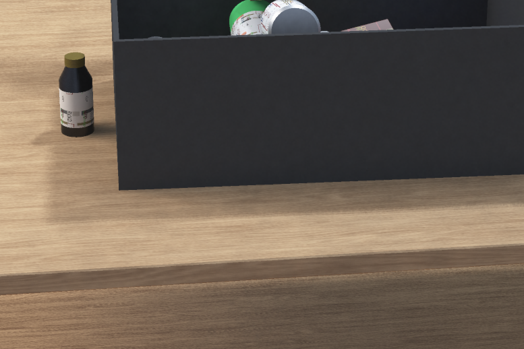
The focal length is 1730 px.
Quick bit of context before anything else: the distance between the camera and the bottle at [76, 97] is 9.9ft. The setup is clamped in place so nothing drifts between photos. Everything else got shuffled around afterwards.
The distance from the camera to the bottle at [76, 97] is 9.9ft.
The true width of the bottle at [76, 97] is 0.2ft.
